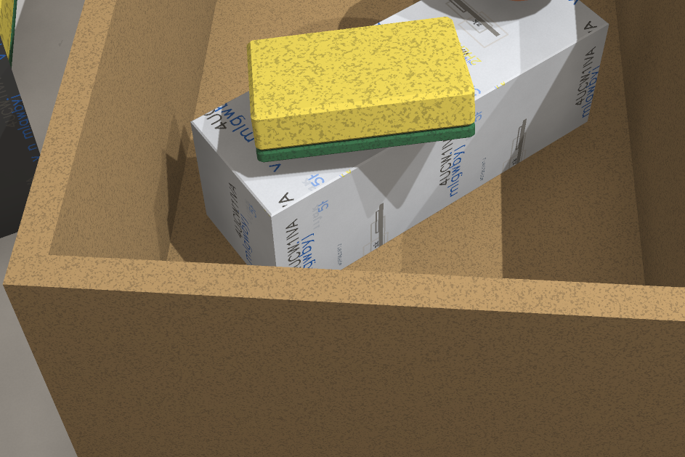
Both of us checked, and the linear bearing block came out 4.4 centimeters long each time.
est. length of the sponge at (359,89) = 9.5 centimeters.
